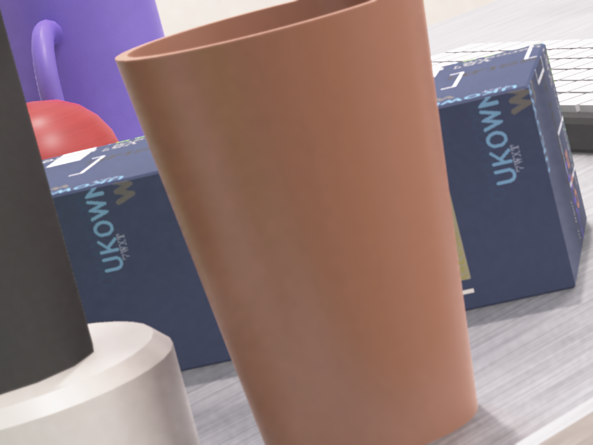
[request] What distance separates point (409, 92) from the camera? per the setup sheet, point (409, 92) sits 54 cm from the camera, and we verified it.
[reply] 54 cm
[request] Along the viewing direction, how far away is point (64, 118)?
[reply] 95.3 cm
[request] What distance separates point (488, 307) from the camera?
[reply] 67.7 cm
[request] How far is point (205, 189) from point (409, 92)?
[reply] 5.3 cm
